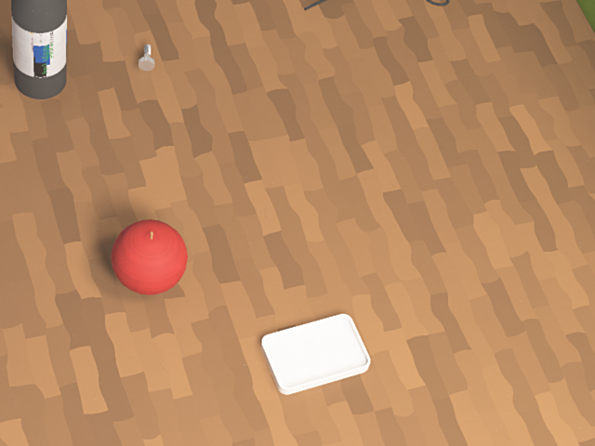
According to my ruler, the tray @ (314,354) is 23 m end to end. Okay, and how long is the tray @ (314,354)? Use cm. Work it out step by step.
23 m can't be right, so I'll go by the picture.
Distance from the camera ≈ 155.1 cm
Endpoints: (268, 367), (361, 340)
Size in pixels = √((361 − 268)² + (367 − 340)²) = 97 px
Focal length ≈ 1480 px
Physical size = distance from the camera × size in pixels / focal length = 155.1 × 97 / 1480 = 10.2 cm
